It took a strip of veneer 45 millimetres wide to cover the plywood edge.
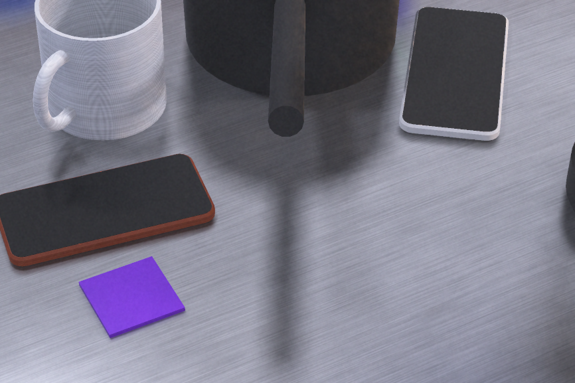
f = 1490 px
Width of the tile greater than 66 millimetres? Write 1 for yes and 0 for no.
0
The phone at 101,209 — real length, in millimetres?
close to 142 millimetres
